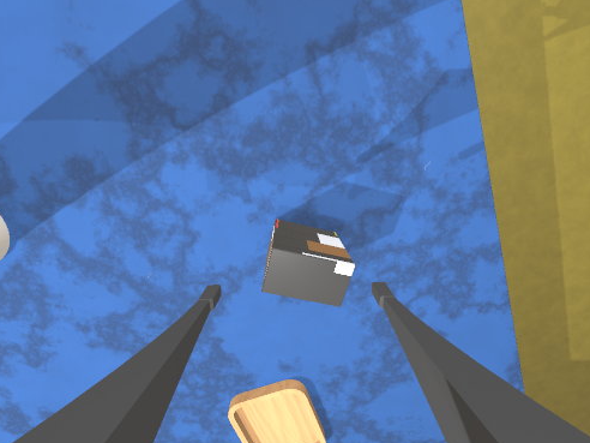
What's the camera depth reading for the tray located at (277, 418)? 14.7 inches
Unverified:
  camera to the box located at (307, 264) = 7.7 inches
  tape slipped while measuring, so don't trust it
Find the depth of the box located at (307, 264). 8.3 inches
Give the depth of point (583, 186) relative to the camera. 39.3 inches
